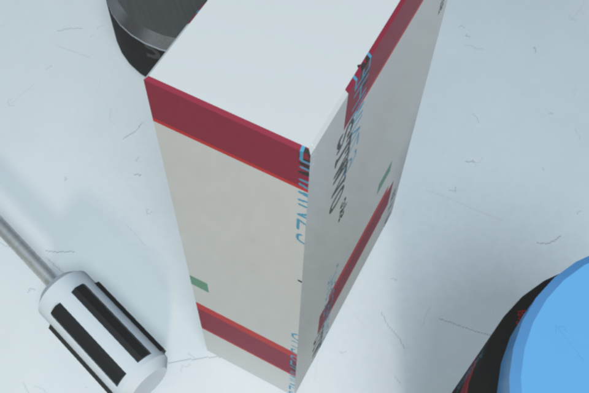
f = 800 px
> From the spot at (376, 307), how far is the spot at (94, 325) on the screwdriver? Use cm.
approximately 10.6 cm
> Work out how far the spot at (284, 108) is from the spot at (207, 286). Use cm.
approximately 9.9 cm
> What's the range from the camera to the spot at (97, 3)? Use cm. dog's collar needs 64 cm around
approximately 38.1 cm
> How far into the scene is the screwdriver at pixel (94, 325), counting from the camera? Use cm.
approximately 27.8 cm
